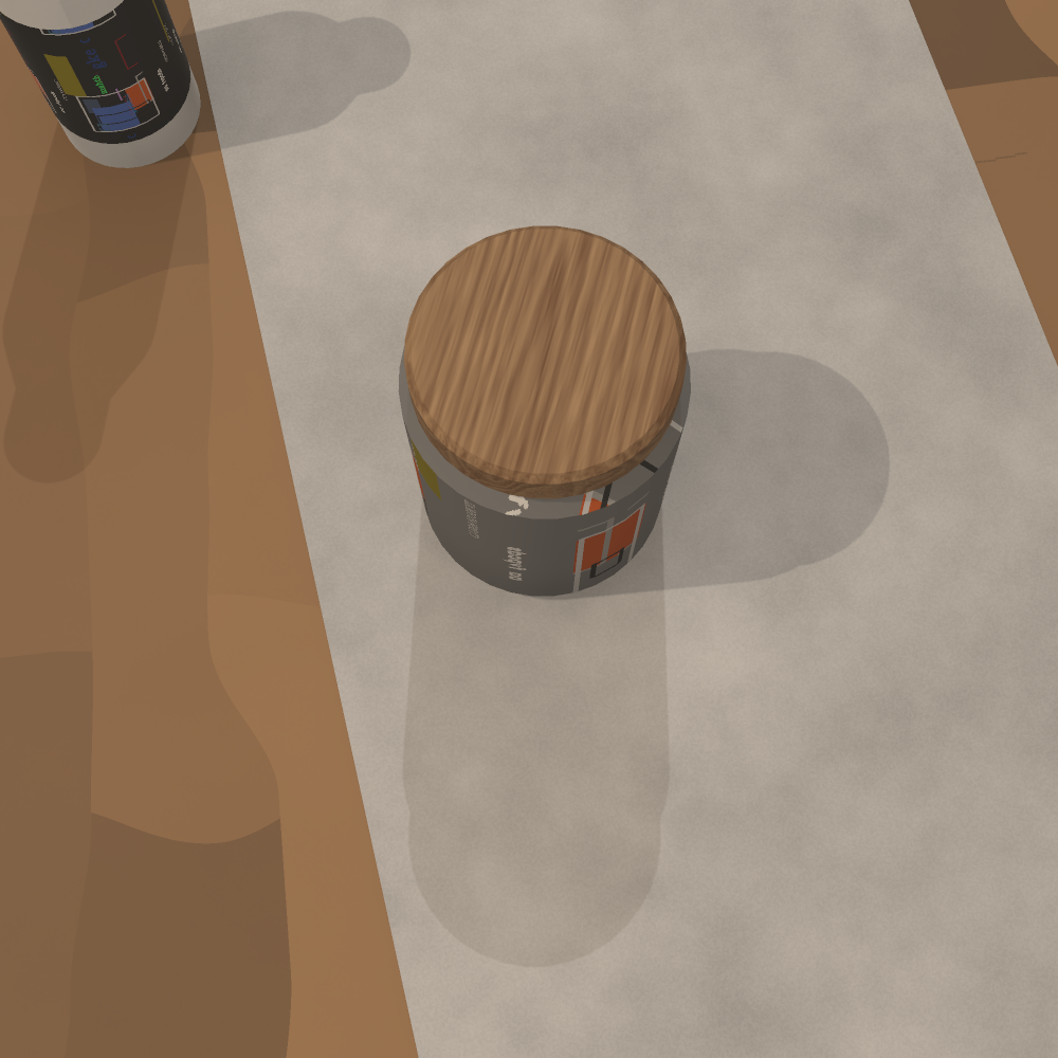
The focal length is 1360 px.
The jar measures 7 cm across.
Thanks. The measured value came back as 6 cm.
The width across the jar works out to 6 cm.
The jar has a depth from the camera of 27 cm.
